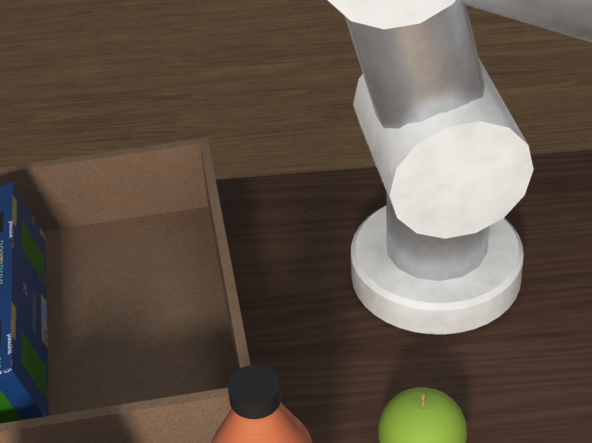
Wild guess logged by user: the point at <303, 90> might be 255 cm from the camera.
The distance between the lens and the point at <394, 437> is 86 cm.
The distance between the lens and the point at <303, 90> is 270.1 cm.
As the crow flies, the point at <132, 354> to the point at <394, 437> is 24.2 cm.
